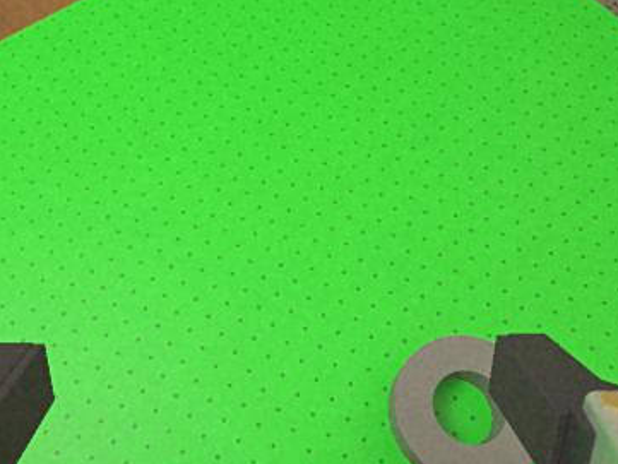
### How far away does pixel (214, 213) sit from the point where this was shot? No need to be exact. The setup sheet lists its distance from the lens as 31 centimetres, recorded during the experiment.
31 centimetres, as you mentioned.

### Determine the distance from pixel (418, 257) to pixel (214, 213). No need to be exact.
It comes to 11 centimetres.

